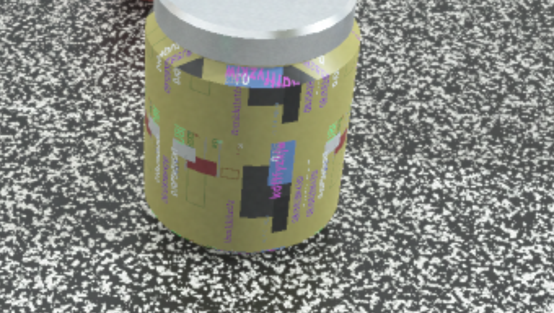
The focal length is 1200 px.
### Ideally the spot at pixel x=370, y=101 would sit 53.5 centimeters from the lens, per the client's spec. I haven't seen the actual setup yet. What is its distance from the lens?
57.3 centimeters.

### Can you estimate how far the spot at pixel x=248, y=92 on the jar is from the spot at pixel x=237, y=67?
1 centimeter.

